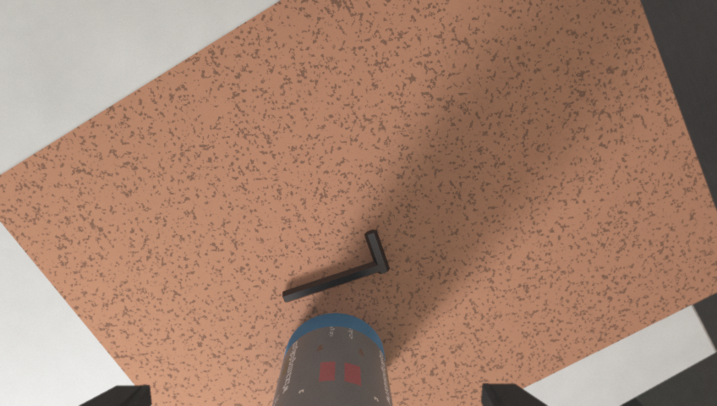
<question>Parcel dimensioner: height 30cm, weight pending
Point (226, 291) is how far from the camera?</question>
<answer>23.2cm</answer>
